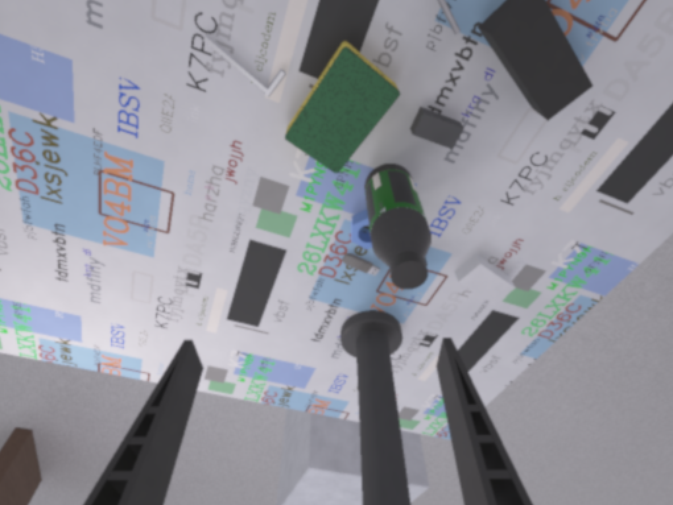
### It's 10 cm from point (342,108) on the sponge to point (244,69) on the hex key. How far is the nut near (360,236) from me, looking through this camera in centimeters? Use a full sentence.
The distance between the lens and the nut near (360,236) is 49 cm.

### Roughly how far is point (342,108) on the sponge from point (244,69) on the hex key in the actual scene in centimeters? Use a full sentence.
The straight-line distance between point (342,108) on the sponge and point (244,69) on the hex key is 10 cm.

